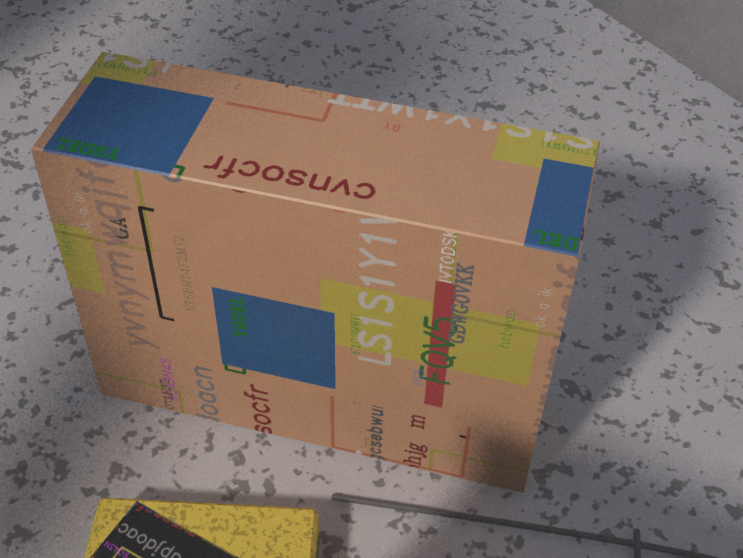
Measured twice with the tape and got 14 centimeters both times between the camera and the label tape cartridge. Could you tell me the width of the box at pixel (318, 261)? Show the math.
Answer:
Distance ≈ 42.6 cm
Edges: (44, 196), (564, 317)
Apparent size = √((564 − 44)² + (317 − 196)²) = 534 px
Focal length ≈ 1060 px
Physical size = distance × apparent size / focal length = 42.6 × 534 / 1060 = 21.5 cm
